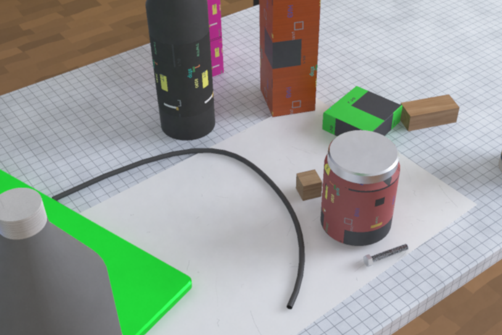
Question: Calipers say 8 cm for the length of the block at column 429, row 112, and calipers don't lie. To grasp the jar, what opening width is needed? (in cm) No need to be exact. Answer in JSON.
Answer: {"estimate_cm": 8}

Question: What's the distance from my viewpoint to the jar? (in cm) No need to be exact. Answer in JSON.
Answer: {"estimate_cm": 77}

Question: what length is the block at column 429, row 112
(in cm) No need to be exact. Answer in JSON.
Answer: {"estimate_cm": 8}

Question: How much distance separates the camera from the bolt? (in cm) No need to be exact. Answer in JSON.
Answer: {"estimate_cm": 81}

